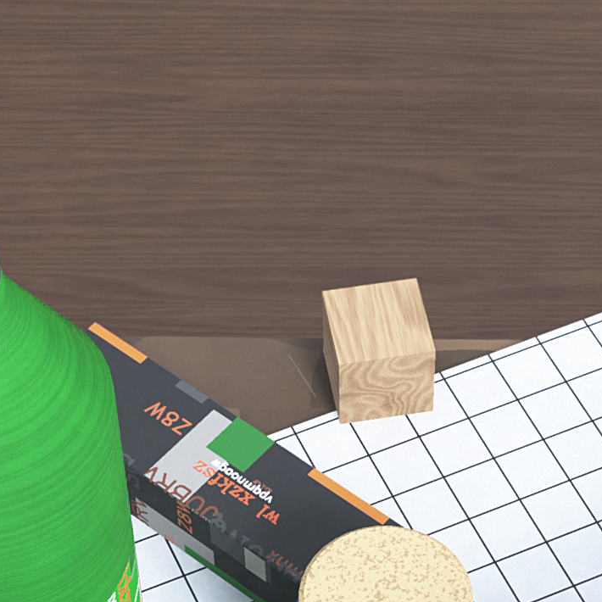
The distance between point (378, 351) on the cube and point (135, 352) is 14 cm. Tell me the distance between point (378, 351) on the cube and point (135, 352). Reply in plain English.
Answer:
14 cm
